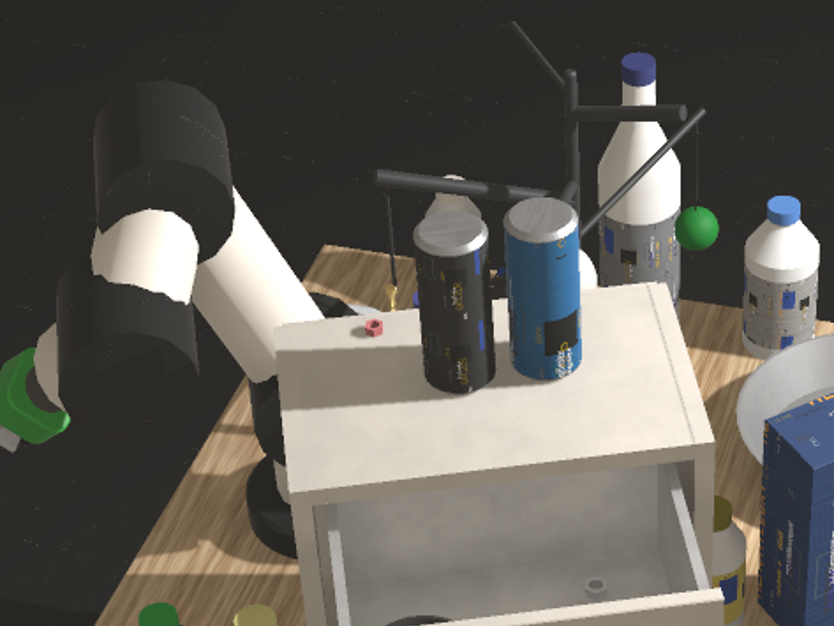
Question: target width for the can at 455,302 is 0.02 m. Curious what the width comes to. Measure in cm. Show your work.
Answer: Depth ≈ 171.1 cm
Opposite edges: (418, 305), (490, 299)
Size in pixels = √((490 − 418)² + (305 − 299)²) = 72 px
Focal length ≈ 2400 px
True size = depth × size in pixels ÷ focal length = 171.1 × 72 ÷ 2400 = 5.1 cm
